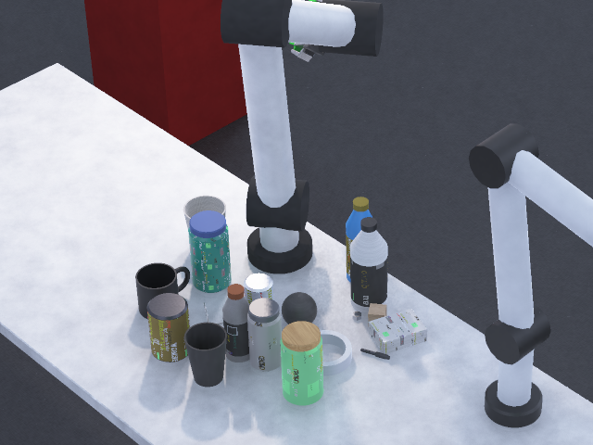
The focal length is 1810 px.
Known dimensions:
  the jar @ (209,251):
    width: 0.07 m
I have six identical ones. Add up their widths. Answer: 0.42 m.
